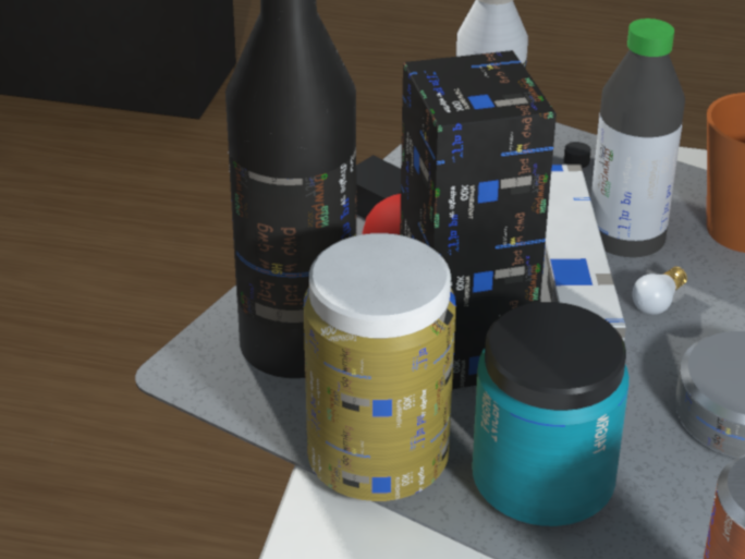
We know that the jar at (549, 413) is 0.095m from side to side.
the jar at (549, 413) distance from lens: 0.863m
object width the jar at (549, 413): 0.095m
